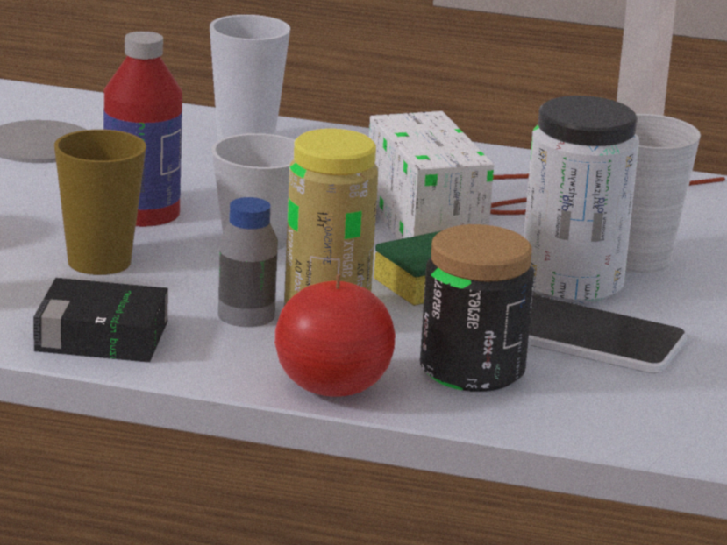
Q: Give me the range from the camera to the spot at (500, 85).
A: approximately 4.13 meters
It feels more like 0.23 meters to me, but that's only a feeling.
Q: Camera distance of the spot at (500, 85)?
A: approximately 4.13 meters
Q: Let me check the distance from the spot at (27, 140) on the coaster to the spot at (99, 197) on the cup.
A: approximately 0.3 meters
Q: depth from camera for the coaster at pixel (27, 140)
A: approximately 2.08 meters
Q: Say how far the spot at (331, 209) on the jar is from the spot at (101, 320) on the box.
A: approximately 0.18 meters
